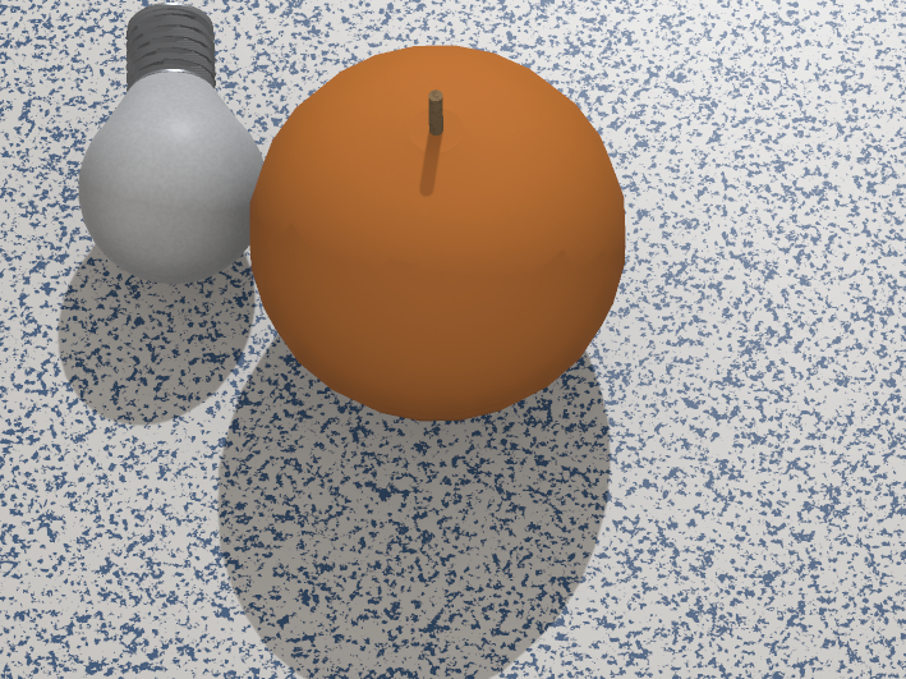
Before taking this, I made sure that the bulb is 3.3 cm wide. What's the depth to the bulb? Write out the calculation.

True size ≈ 3.3 cm (from the question)
Edges: (98, 130), (262, 158)
Size in the image = √((262 - 98)² + (158 - 130)²) = 166 px
Focal length ≈ 5440 px
Depth = focal length · true size / size in the image = 5440 · 3.3 / 166 = 108.1 cm
